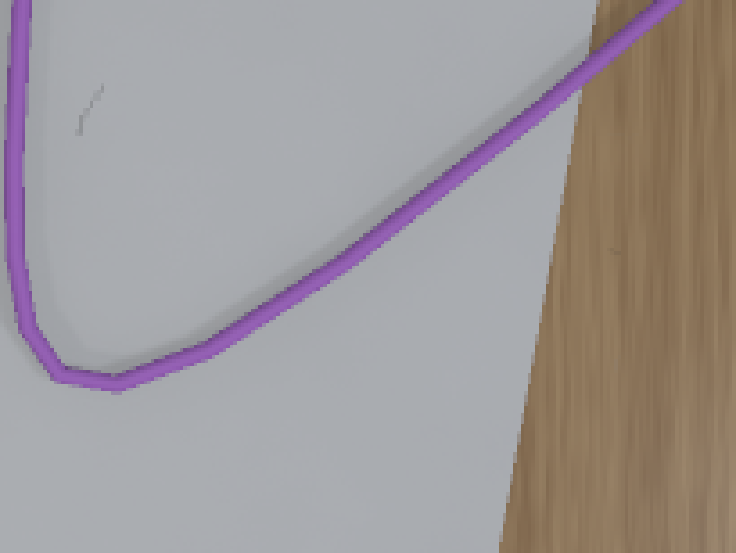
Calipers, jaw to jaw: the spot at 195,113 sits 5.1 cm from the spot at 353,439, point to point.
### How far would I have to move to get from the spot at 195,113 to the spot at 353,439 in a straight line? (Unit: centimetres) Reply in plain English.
I get 5.1 cm.

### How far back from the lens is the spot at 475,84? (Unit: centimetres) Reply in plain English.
The depth is 17.2 cm.

